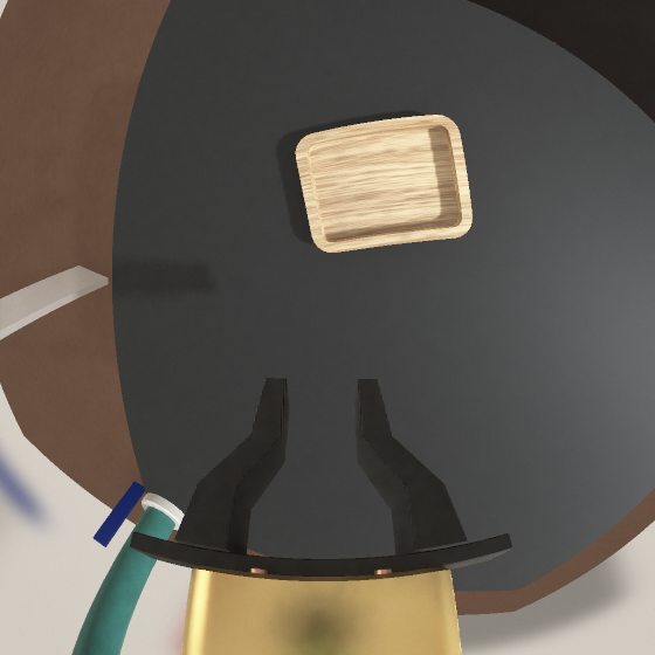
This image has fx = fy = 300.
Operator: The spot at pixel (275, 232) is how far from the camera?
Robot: I'd estimate 20.4 cm.
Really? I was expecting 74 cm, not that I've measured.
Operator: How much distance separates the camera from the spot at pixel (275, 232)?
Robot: Maybe 20.4 cm.
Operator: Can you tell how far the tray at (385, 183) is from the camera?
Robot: That's 17.5 cm.
